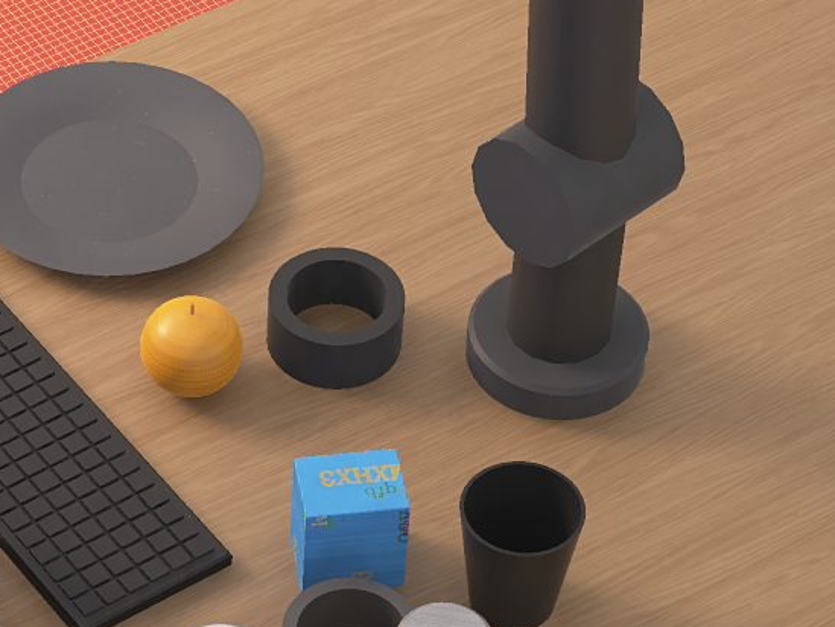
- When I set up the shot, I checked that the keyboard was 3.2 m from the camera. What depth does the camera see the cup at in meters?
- The depth is 3.09 m.
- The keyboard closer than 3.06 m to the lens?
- No
